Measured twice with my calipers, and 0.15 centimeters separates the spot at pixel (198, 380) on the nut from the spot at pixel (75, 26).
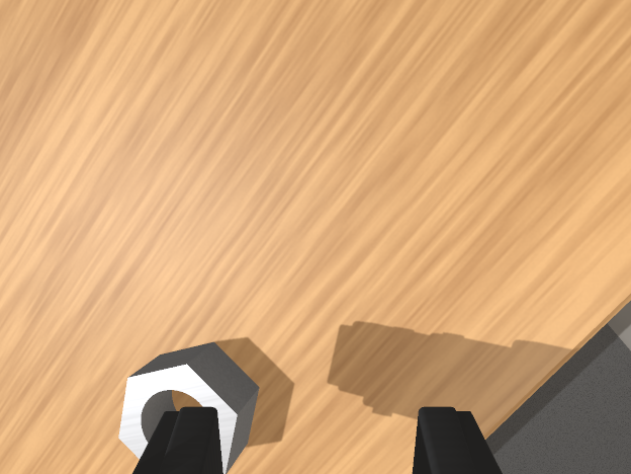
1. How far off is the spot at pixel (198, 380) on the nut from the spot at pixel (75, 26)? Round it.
That 0.15 centimeters doesn't fit this picture. I'd estimate 10 centimeters.
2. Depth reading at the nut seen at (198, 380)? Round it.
14 centimeters
